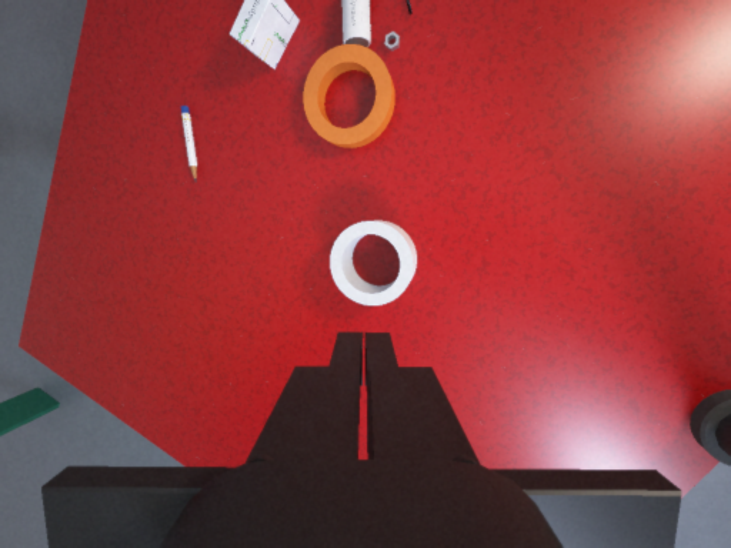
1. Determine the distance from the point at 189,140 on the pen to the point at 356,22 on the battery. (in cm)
The segment joining the point at 189,140 on the pen and the point at 356,22 on the battery has a length of 28.8 centimetres.
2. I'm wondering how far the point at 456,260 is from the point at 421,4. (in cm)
Taking depth into account, the point at 421,4 and the point at 456,260 are 30.9 centimetres apart.
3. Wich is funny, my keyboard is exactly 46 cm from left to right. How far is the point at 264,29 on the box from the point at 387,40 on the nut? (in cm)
Straight-line distance, the point at 264,29 on the box to the point at 387,40 on the nut: 14.7 centimetres.
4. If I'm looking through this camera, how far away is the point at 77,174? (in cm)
The scene depth at the point at 77,174 is 56.3 centimetres.
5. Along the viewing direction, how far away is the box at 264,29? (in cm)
The box at 264,29 is at a depth of 39.1 centimetres.
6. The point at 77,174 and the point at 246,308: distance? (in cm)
Measured point to point, the point at 77,174 and the point at 246,308 are 37.9 centimetres apart.
